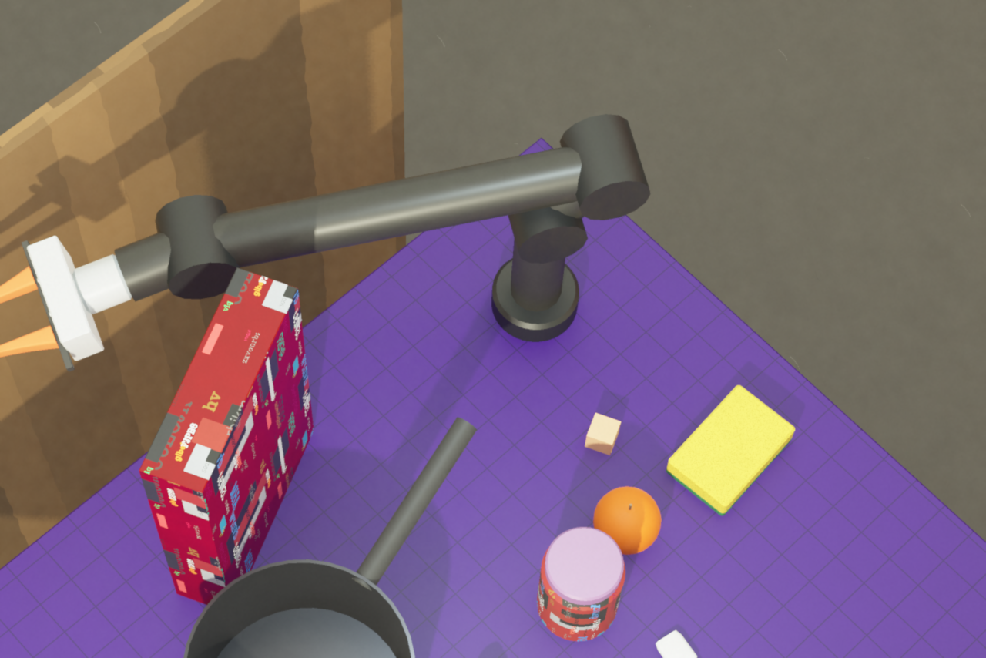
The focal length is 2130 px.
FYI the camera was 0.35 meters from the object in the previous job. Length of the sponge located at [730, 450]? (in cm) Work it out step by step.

Distance from the camera ≈ 202.9 cm
Endpoints: (692, 492), (768, 407)
Span in the image = √((768 - 692)² + (492 - 407)²) = 114 px
True span = distance from the camera · span in the image / focal length = 202.9 · 114 / 2130 = 10.9 cm
